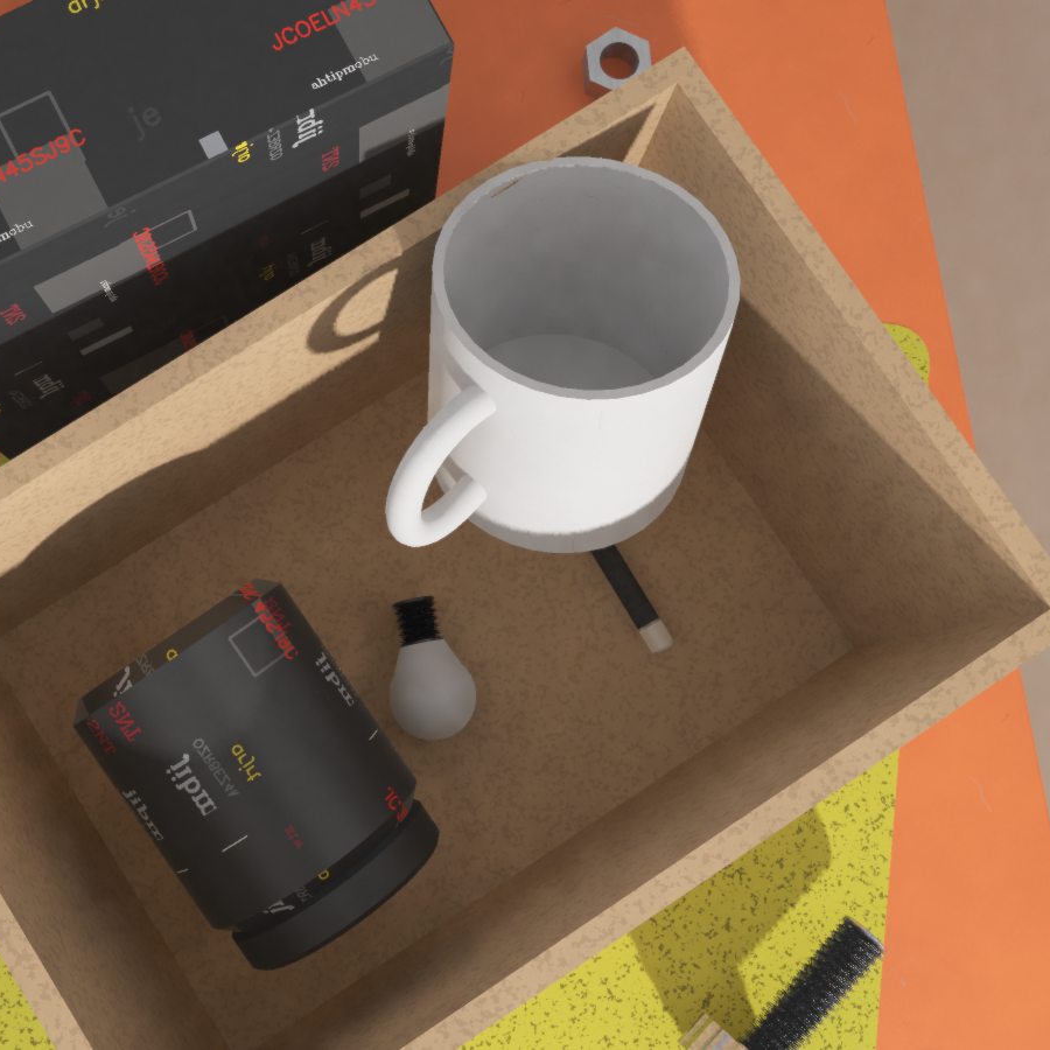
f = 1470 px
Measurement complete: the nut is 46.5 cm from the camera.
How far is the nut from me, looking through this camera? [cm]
46.5 cm

